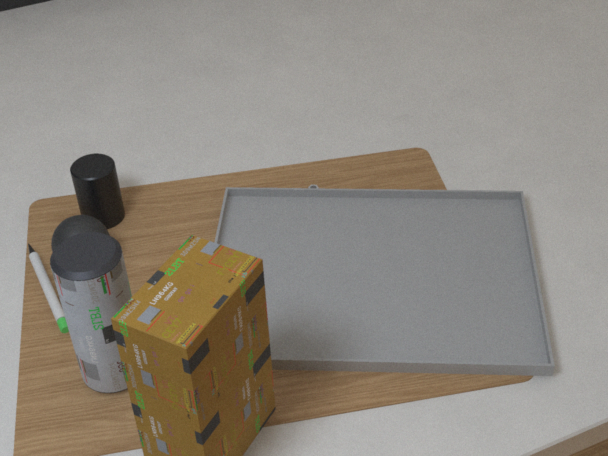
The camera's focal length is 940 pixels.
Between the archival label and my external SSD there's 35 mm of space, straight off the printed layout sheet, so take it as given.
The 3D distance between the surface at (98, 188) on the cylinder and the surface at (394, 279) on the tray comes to 292 mm.
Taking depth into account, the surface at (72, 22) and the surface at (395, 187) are 554 mm apart.
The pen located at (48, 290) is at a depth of 853 mm.
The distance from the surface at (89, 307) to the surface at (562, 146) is 555 mm.
